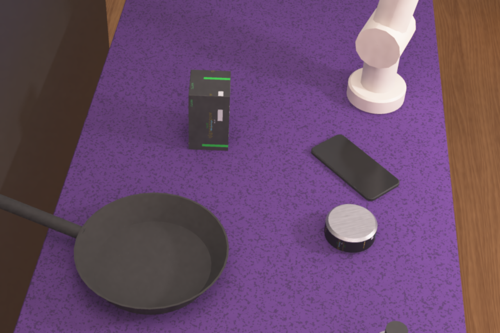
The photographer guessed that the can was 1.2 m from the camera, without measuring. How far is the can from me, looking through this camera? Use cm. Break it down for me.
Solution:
True size ≈ 8.2 cm
Edge pixels: (325, 224), (375, 232)
Size in pixels = sqrt((375 - 325)^2 + (232 - 224)^2) = 51 px
Focal length ≈ 910 px
Depth = focal length * true size / size in pixels = 910 * 8.2 / 51 = 146.3 cm
